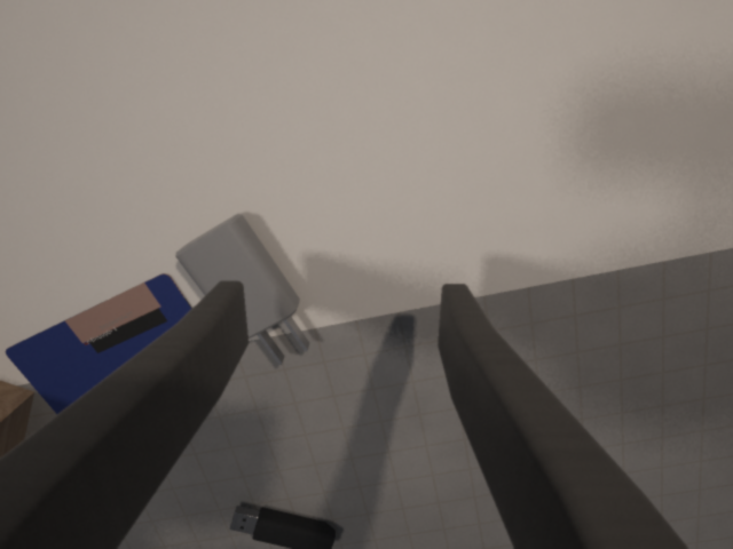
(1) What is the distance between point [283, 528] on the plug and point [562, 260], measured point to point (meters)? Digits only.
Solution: 0.182
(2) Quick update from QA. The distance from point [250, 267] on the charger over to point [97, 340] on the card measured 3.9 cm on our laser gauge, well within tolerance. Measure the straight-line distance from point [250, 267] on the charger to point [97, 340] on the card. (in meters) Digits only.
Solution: 0.039
